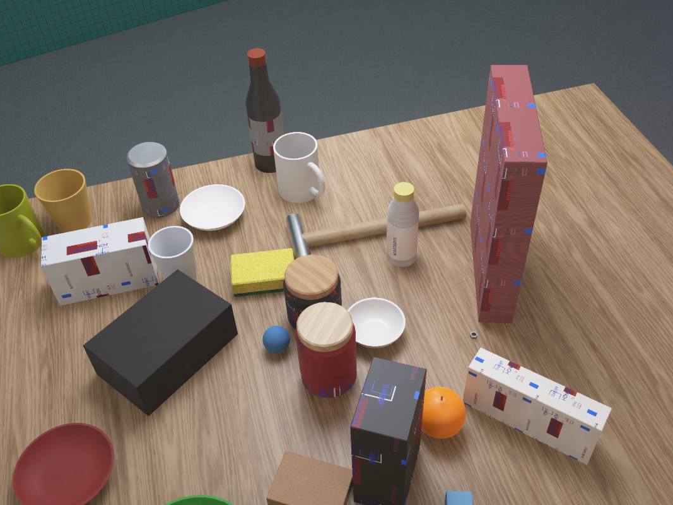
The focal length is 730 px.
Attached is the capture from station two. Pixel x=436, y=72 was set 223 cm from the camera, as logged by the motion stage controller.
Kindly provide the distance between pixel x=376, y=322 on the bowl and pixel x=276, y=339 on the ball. Around 12 cm
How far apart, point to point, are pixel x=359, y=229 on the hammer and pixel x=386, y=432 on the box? Around 37 cm
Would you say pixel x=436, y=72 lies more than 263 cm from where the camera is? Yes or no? No
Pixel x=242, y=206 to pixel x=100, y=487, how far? Around 39 cm
